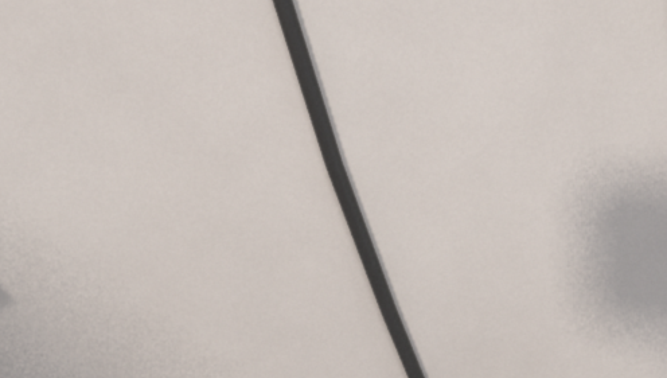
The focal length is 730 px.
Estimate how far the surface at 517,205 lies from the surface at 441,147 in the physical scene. 0.7 inches
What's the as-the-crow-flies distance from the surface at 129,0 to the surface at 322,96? 1.4 inches
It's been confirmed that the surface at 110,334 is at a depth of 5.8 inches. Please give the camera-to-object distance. 5.8 inches
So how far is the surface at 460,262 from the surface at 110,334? 2.7 inches
